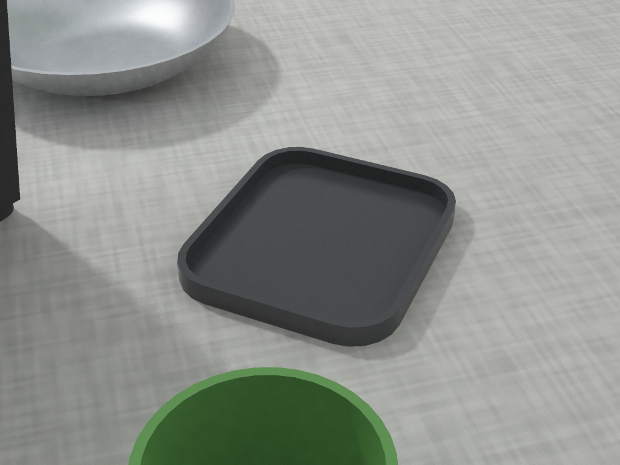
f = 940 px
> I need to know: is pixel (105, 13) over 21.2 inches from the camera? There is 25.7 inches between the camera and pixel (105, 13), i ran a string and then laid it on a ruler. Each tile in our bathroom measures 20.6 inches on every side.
yes
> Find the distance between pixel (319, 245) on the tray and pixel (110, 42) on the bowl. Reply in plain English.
It comes to 10.2 inches.
